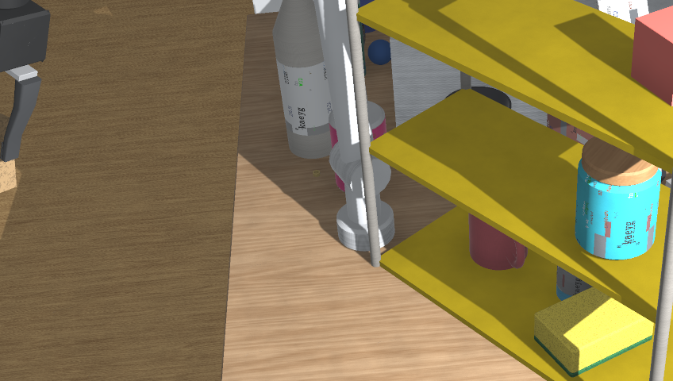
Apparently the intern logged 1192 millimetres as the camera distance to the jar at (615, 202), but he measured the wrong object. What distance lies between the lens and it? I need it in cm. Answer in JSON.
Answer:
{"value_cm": 103.9}
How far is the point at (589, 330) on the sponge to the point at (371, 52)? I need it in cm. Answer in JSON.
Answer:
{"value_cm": 68.5}
